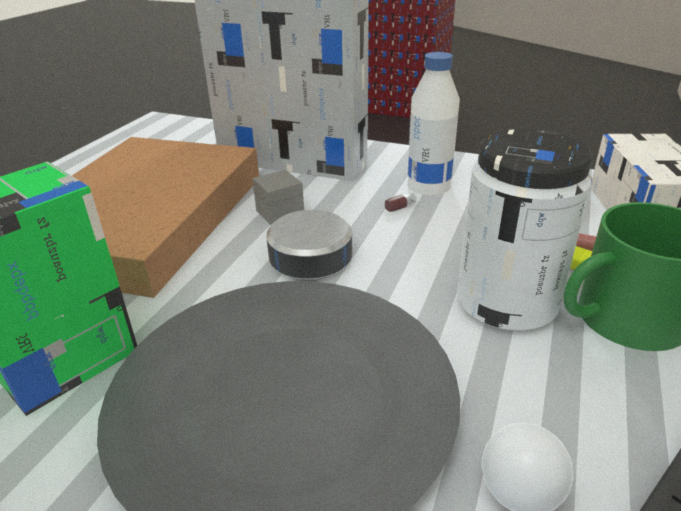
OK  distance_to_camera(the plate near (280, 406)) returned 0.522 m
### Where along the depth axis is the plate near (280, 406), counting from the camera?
0.522 m.

